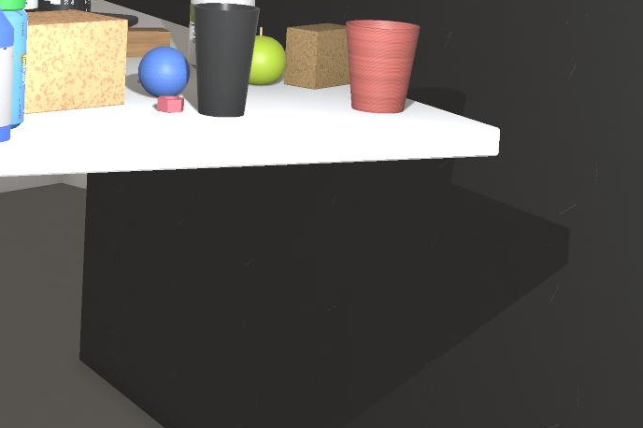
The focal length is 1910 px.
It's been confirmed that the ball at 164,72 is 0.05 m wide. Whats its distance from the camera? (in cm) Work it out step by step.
Actual size = 5.0 cm (as stated)
Endpoints: (138, 71), (189, 71)
Size in the image = 189 - 138 = 51 px
Distance = focal length * actual size / size in the image = 1910 * 5.0 / 51 = 187.3 cm
